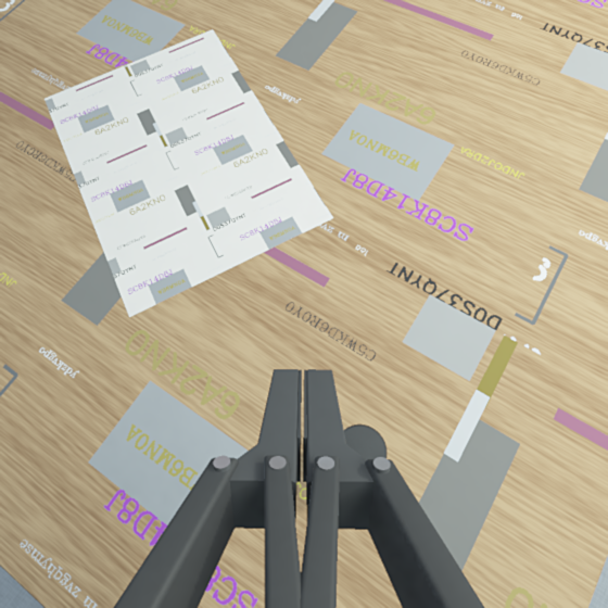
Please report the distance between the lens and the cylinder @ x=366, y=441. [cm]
~28cm.
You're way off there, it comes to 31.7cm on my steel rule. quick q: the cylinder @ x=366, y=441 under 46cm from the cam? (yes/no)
Yes.
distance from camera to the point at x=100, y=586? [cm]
~34.4cm.
